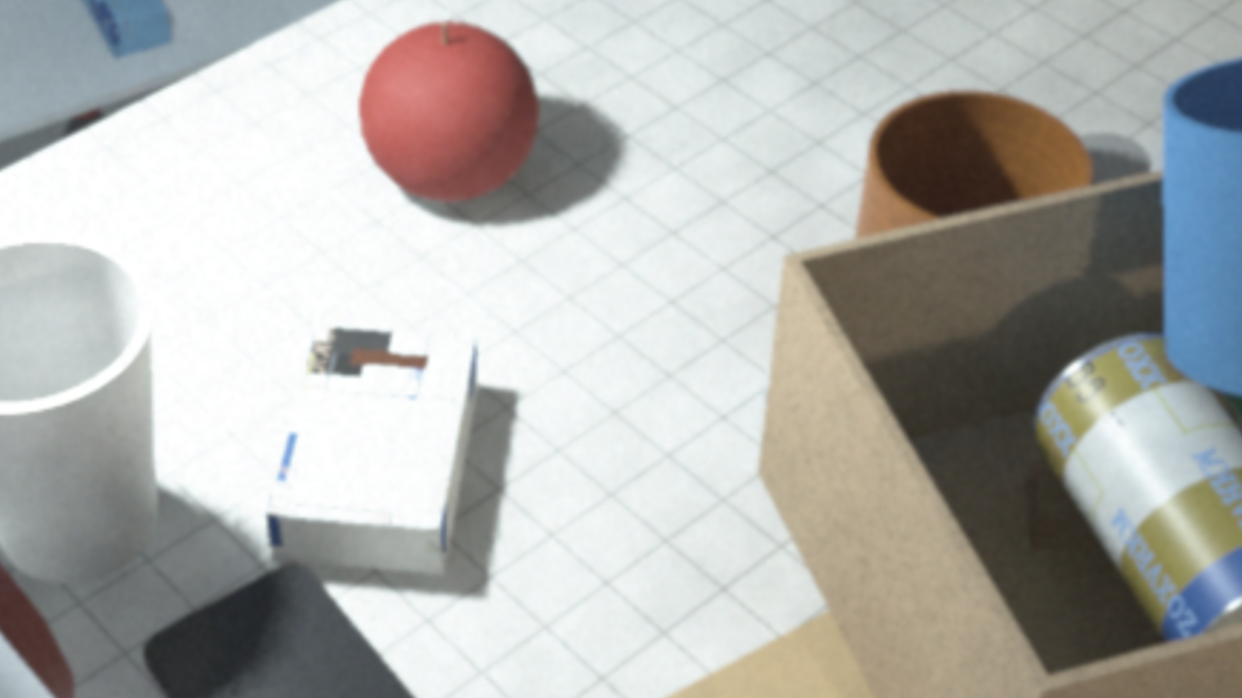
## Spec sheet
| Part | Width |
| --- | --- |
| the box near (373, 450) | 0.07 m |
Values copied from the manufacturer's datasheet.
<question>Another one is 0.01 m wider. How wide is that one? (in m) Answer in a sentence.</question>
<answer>It works out to 0.08 m.</answer>
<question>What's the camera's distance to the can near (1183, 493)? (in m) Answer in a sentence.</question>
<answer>The camera is 0.69 m from the can near (1183, 493).</answer>
